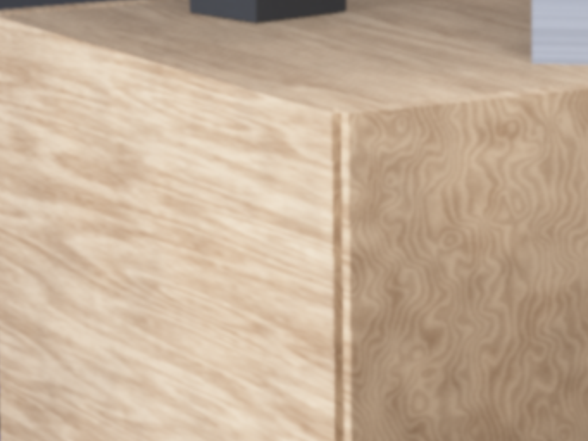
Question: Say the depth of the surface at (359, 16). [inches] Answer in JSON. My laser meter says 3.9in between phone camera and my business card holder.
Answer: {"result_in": 52.9}

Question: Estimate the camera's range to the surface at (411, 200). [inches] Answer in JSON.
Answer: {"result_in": 44.5}

